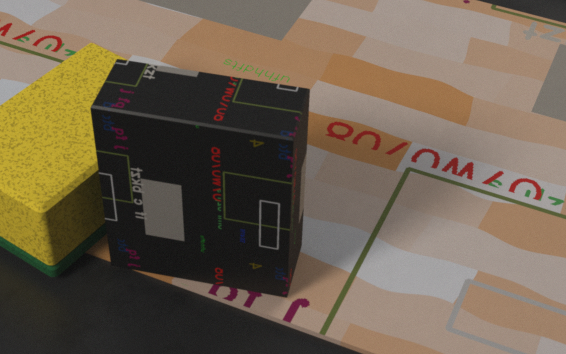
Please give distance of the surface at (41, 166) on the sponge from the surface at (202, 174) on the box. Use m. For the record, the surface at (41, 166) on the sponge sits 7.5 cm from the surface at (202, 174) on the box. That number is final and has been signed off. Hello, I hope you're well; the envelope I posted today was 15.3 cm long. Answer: 0.075 meters.
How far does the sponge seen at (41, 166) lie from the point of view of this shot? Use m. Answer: 0.428 meters.
